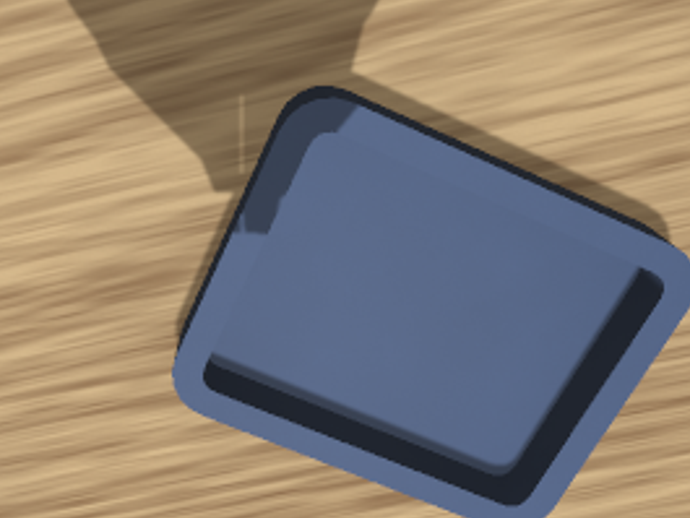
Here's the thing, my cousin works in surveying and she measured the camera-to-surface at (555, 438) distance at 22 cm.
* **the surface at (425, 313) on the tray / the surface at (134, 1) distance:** 10 cm.
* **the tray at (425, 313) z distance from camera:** 21 cm.
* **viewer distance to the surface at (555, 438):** 22 cm.
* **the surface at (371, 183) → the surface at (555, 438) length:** 8 cm.
